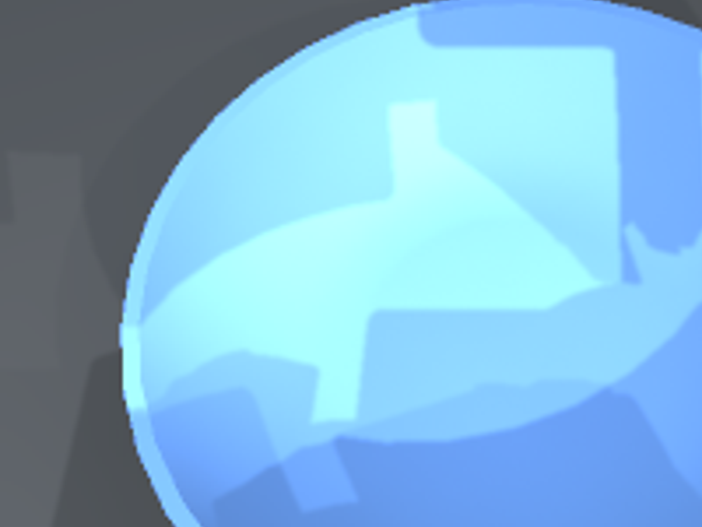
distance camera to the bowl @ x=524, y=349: 222 mm
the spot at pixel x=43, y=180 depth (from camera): 261 mm
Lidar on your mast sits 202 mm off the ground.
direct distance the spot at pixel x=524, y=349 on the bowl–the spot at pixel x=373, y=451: 34 mm
